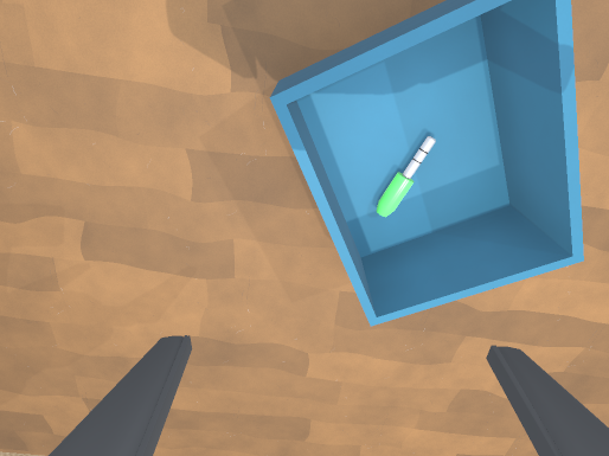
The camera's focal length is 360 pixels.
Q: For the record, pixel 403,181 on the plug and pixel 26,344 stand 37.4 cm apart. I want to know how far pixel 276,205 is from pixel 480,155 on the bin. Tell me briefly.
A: I get 14.7 cm.
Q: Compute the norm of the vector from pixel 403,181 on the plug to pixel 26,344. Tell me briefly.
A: 37.4 cm
